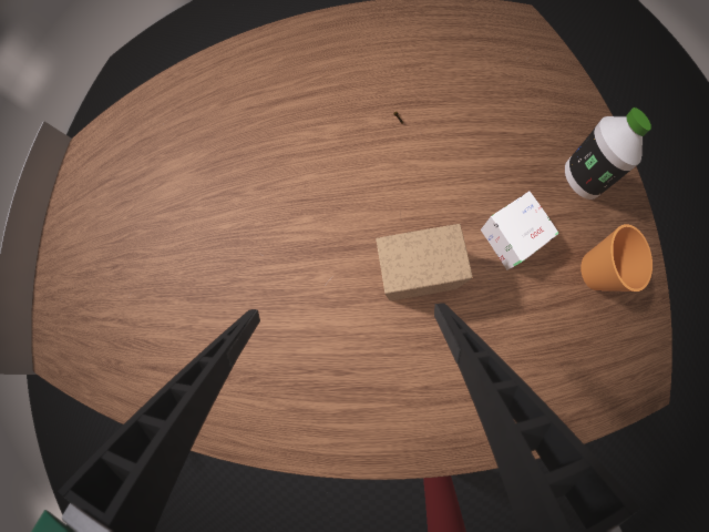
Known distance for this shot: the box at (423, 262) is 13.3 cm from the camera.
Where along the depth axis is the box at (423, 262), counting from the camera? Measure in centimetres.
13.3
